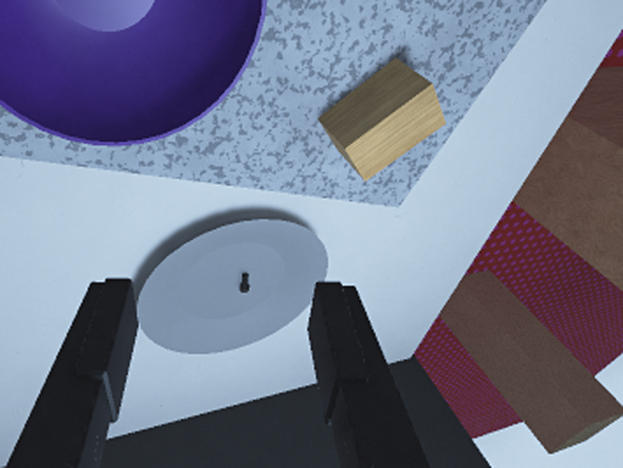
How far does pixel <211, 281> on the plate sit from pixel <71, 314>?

6.5 inches.

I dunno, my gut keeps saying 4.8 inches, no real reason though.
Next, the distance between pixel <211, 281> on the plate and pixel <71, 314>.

6.5 inches.

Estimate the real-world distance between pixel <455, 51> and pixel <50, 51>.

14.1 inches.

